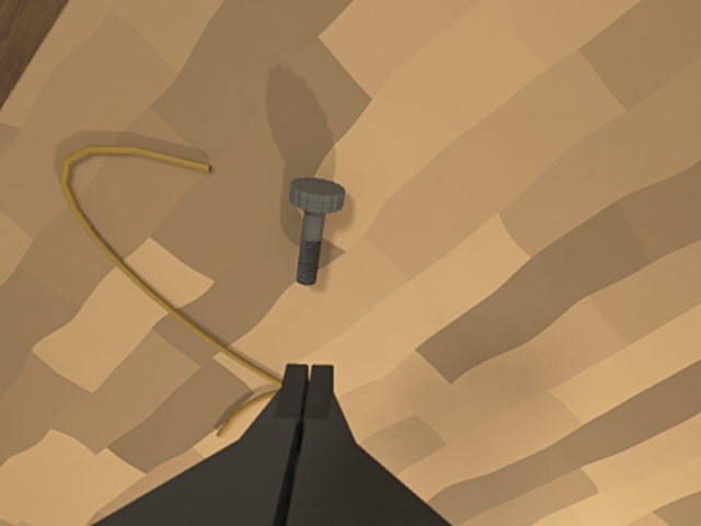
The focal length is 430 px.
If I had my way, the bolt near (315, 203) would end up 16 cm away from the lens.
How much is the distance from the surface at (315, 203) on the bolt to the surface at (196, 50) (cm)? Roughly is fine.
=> About 9 cm
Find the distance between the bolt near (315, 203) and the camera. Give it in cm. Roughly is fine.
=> About 21 cm
